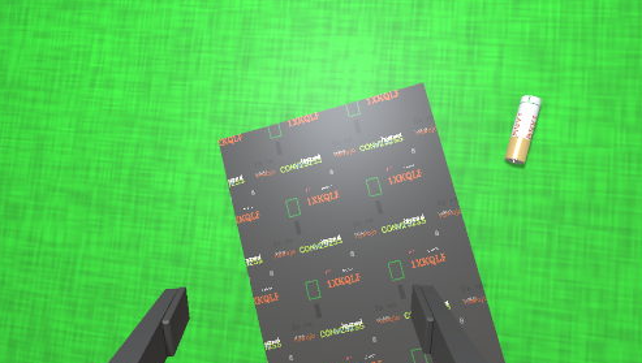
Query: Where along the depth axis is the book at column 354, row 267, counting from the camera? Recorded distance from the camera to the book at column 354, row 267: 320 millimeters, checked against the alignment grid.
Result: According to the information above, 320 millimeters.
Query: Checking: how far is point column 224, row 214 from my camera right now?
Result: It's 366 millimeters away.
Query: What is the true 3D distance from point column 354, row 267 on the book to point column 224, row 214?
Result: 120 millimeters
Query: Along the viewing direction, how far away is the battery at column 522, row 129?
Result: The depth is 331 millimeters.
